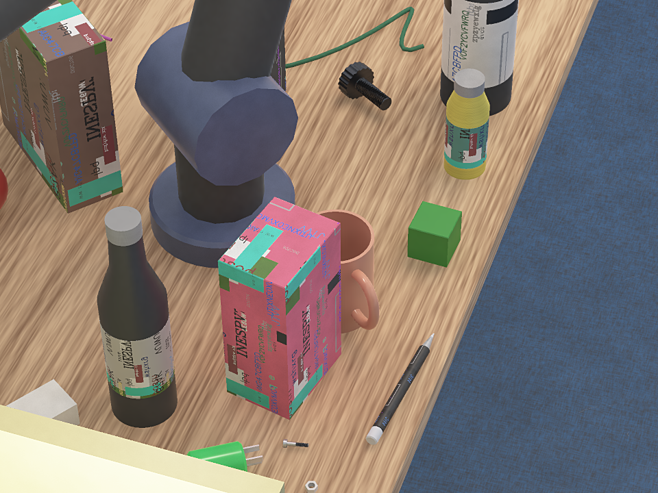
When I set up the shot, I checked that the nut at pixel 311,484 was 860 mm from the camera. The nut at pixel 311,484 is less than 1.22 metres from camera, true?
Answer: yes
